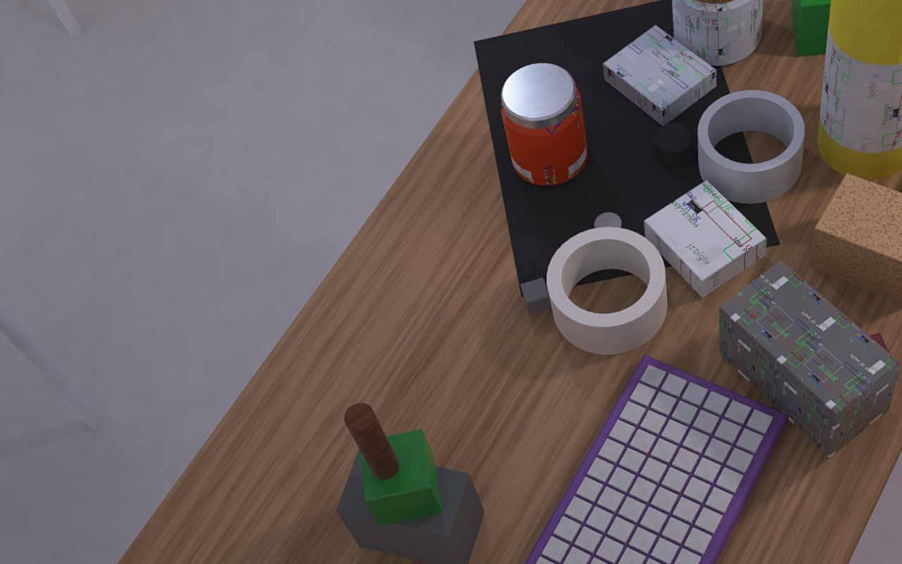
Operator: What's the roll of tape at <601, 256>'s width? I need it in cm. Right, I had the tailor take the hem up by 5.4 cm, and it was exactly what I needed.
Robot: about 9.8 cm
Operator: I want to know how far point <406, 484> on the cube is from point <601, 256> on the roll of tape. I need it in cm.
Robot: about 31.3 cm
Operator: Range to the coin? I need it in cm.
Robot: about 119.4 cm
